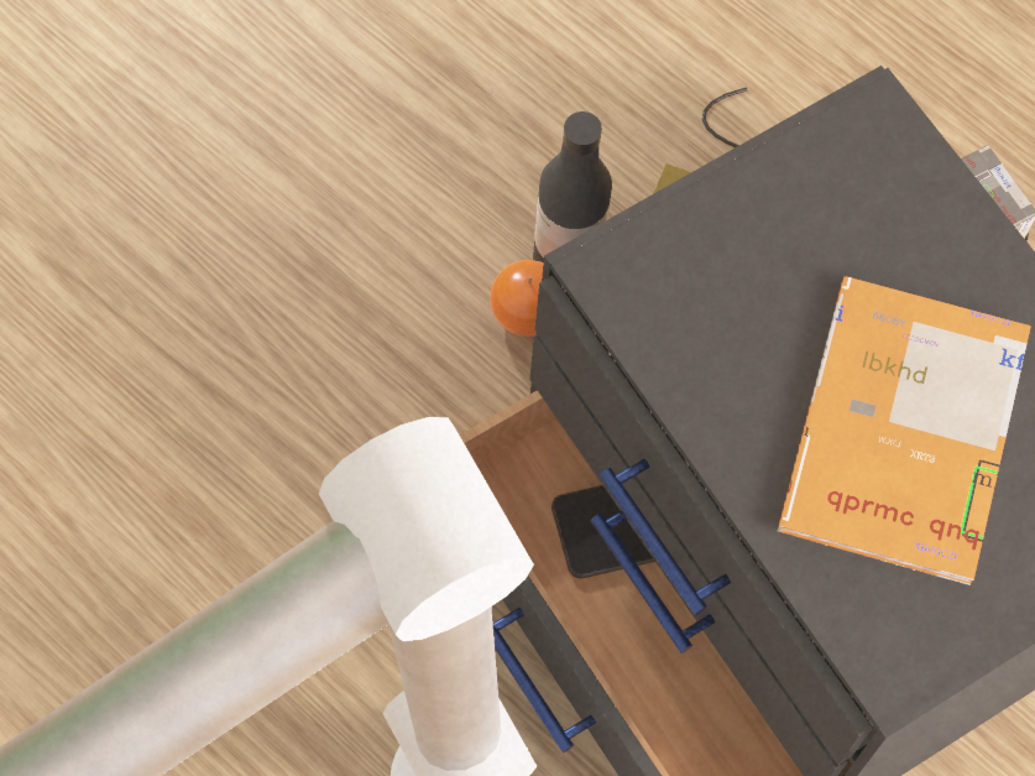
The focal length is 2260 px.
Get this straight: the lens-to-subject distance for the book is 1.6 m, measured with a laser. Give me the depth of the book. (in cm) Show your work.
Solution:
Distance from the camera = 160.0 cm (given)
No estimate is needed, so the answer is 160.0 cm.
